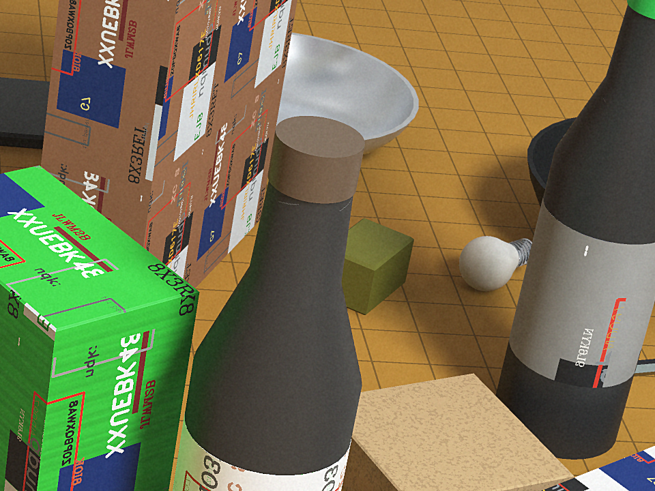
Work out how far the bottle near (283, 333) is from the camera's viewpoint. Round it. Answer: 0.71 metres
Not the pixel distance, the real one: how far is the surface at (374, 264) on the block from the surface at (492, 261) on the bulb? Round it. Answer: 0.07 metres
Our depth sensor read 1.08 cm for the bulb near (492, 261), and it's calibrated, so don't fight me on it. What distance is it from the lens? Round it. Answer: Roughly 1.08 metres. The 1.08 cm figure must have the wrong number or unit.
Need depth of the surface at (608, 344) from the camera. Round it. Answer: 0.94 metres
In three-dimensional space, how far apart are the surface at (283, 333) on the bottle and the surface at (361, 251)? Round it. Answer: 0.35 metres
